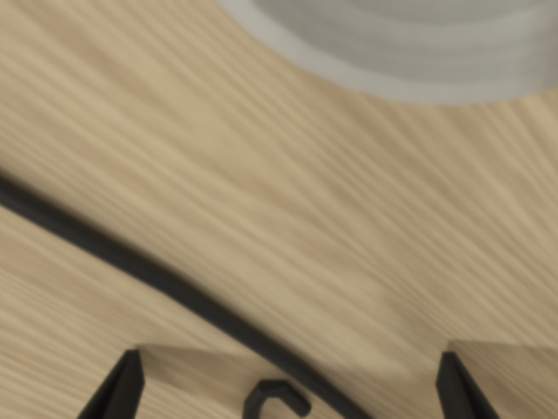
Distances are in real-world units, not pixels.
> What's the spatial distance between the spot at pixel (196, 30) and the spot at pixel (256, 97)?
15 millimetres
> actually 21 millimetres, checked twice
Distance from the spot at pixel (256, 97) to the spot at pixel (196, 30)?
21 millimetres
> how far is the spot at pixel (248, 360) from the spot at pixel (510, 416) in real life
110 millimetres
